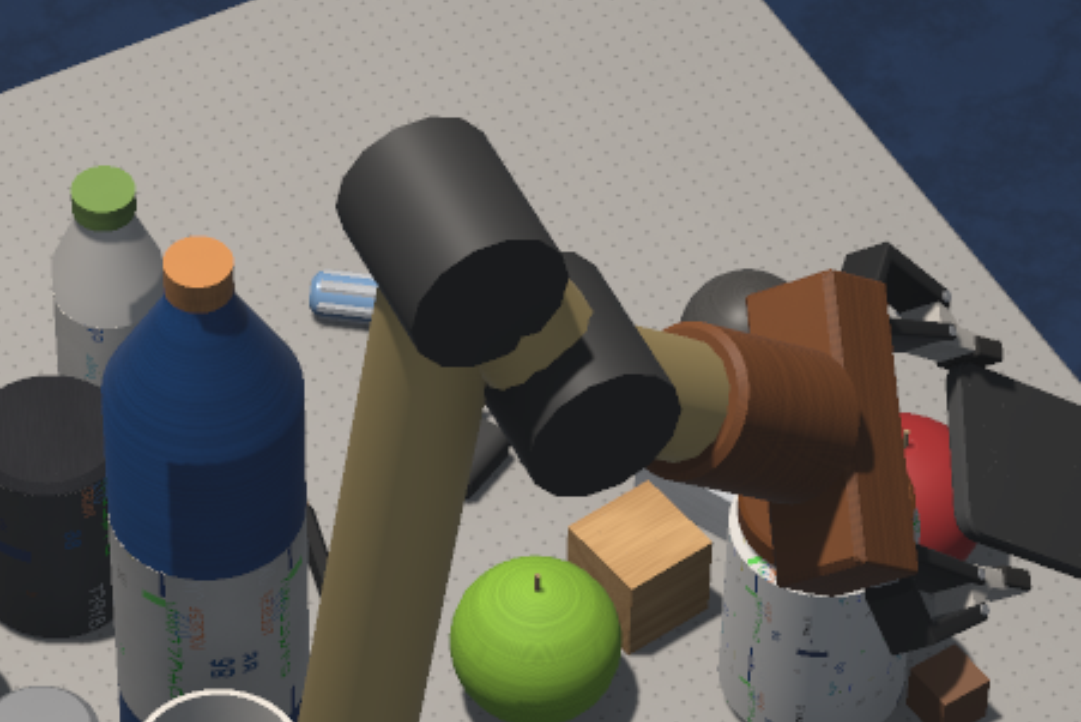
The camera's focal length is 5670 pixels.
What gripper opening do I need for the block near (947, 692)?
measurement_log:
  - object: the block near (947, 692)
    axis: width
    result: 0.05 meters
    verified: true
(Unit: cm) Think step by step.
Physical span = 5.0 cm (as stated)
No estimate is needed, so the answer is 5.0 cm.
